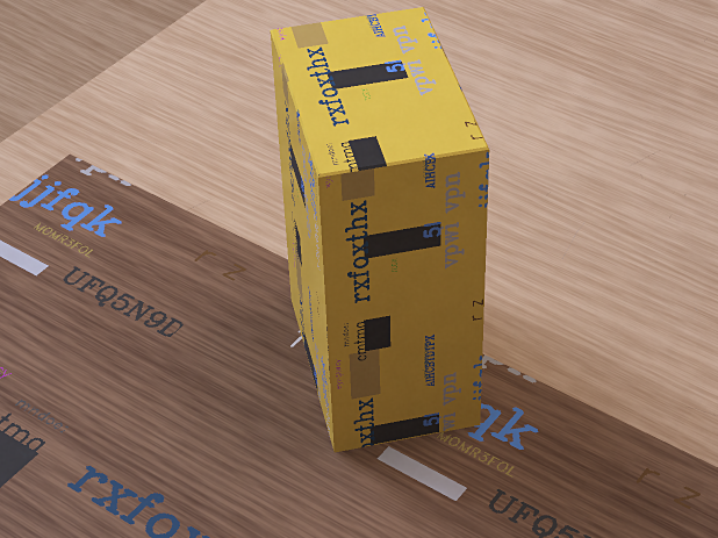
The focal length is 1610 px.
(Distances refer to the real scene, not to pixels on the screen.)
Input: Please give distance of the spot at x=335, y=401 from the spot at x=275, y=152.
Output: 206 millimetres
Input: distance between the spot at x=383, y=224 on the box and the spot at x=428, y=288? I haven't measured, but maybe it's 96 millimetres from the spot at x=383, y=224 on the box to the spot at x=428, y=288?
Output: 39 millimetres
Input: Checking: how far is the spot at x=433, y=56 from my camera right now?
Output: 612 millimetres
